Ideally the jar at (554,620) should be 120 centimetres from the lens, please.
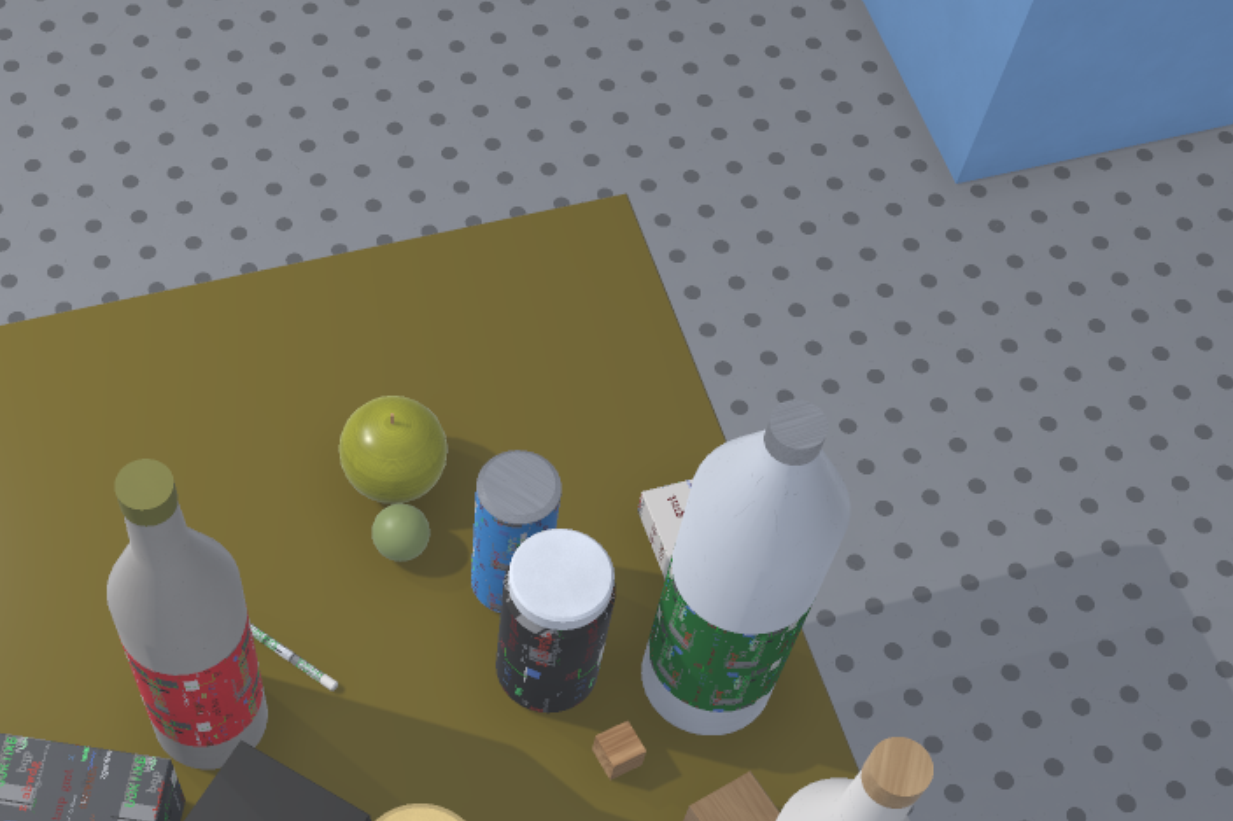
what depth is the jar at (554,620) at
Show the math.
Actual size ≈ 6.5 cm
Edges: (501, 610), (606, 631)
Size in pixels = √((606 - 501)² + (631 - 610)²) = 107 px
Focal length ≈ 1700 px
Distance = focal length × actual size / size in pixels = 1700 × 6.5 / 107 = 103.3 cm
